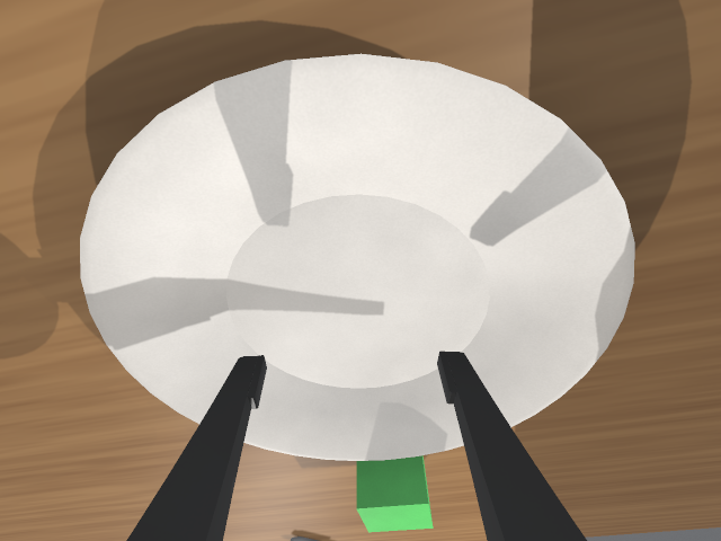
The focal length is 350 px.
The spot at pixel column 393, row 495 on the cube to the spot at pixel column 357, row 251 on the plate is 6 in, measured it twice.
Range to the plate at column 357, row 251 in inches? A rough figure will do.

5

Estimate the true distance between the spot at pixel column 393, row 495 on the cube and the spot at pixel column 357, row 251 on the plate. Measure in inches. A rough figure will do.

6

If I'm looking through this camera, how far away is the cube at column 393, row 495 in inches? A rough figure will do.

8

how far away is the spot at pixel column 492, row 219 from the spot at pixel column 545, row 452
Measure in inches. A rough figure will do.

8

